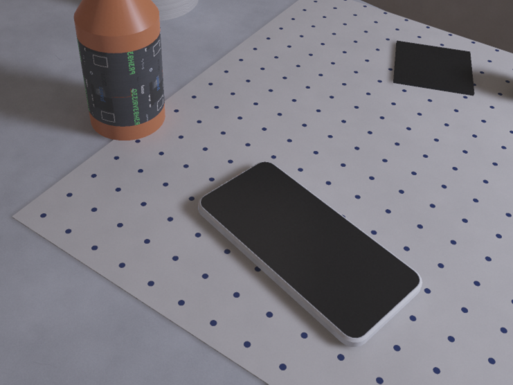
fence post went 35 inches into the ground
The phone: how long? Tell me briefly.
The longest visible dimension of the phone is 6 inches.
